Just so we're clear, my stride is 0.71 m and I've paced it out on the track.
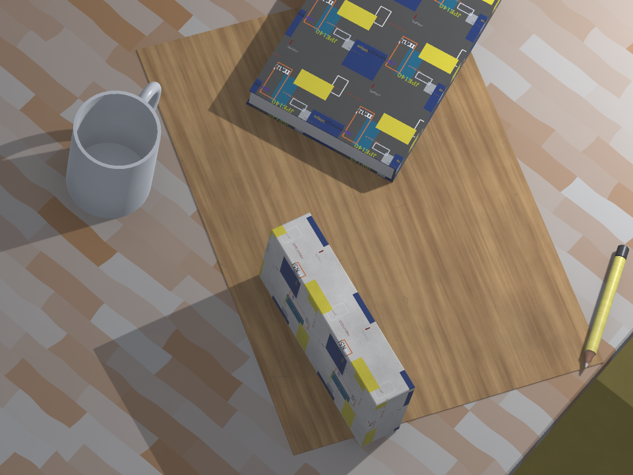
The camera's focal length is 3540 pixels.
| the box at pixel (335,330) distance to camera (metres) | 2.88 |
